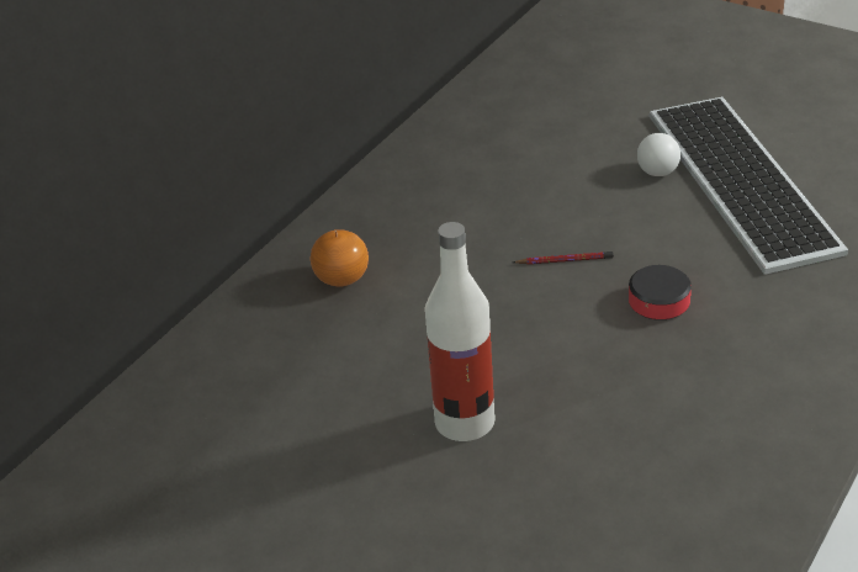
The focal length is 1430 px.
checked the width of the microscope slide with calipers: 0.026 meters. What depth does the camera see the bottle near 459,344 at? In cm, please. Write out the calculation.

Physical size ≈ 7.5 cm
Endpoints: (426, 333), (490, 329)
Size in the image = √((490 − 426)² + (333 − 329)²) = 64 px
Depth = focal length × physical size ÷ size in the image = 1430 × 7.5 ÷ 64 = 167.6 cm
